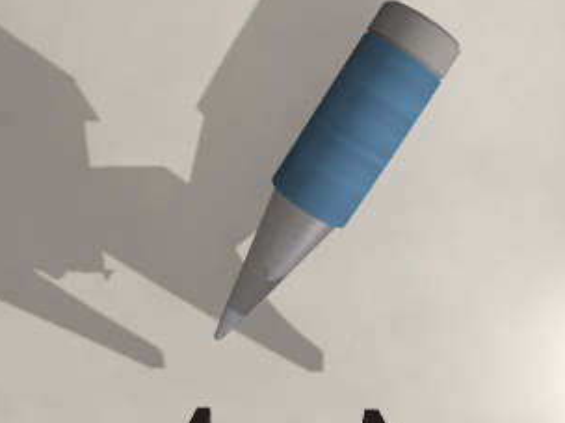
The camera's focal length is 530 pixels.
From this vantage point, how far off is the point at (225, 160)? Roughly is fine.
0.12 meters.
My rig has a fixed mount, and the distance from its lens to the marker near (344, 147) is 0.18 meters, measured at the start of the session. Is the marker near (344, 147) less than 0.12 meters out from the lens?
No.
